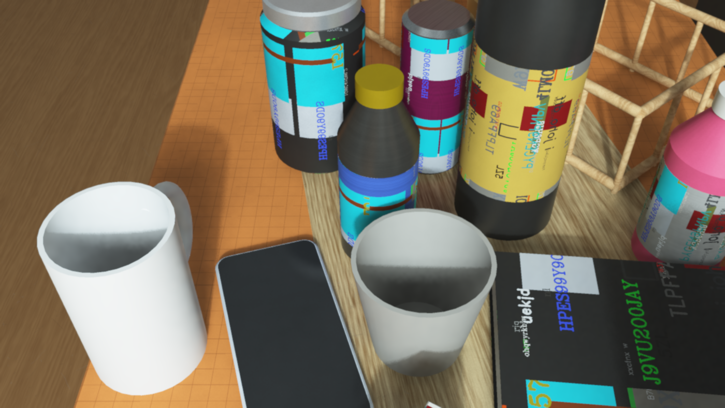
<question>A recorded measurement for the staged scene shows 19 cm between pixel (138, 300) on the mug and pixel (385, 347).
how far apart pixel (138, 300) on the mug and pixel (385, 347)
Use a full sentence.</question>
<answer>A straight line from pixel (138, 300) on the mug to pixel (385, 347) would be 19 cm long.</answer>
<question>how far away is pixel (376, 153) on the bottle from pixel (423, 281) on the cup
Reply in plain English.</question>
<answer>Straight-line distance, pixel (423, 281) on the cup to pixel (376, 153) on the bottle: 12.3 cm.</answer>
